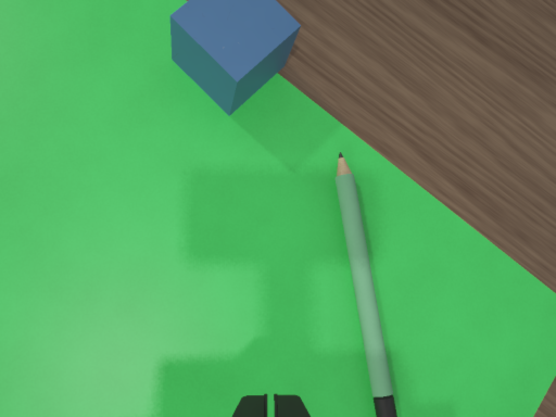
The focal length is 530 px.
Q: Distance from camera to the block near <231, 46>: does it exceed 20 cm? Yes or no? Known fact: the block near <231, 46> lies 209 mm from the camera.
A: Yes
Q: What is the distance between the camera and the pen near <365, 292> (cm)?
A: 22.9
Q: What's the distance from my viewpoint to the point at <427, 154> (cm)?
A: 25.7
